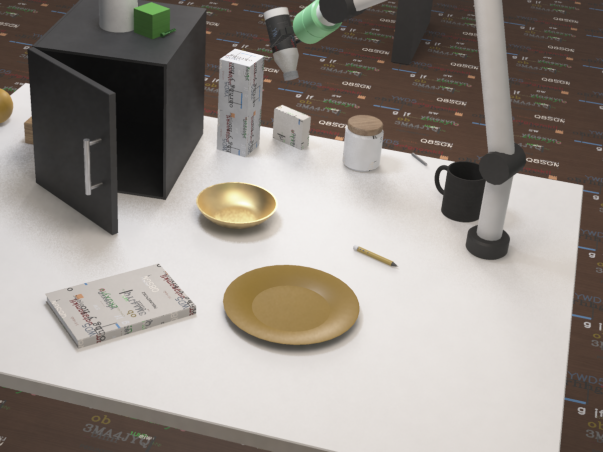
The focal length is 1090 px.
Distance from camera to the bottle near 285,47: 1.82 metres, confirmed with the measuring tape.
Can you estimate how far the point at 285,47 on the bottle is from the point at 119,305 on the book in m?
0.55

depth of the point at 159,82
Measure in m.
1.98

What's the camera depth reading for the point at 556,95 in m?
3.79

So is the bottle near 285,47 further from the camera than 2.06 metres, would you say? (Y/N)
N

